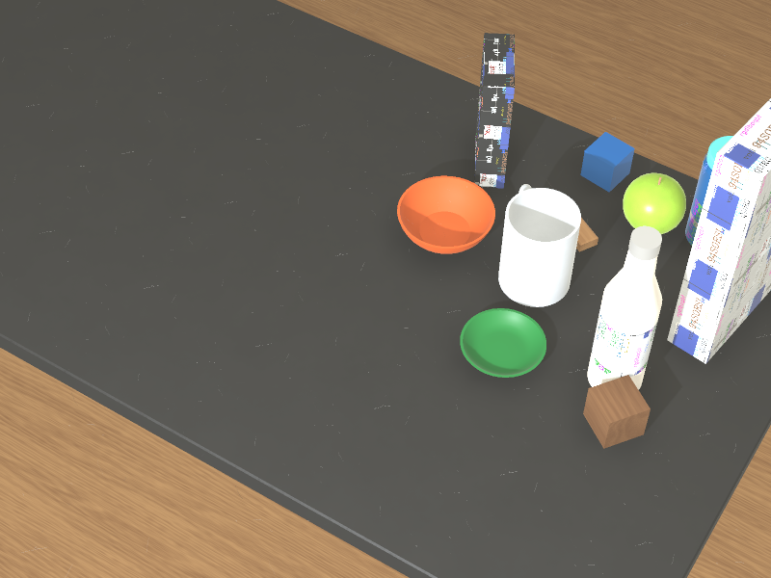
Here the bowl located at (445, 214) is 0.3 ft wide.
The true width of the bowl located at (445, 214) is 0.3 ft.
